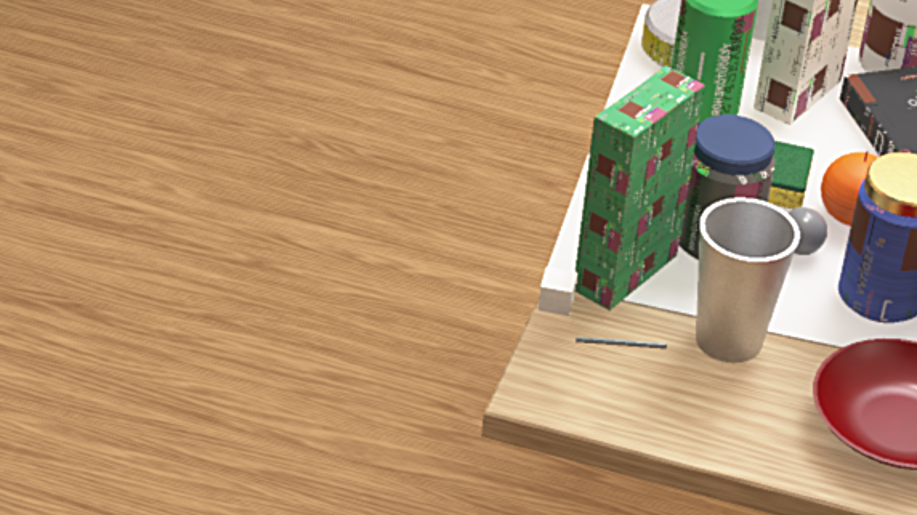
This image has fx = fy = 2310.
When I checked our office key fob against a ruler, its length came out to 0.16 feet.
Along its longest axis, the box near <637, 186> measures 0.6 feet.
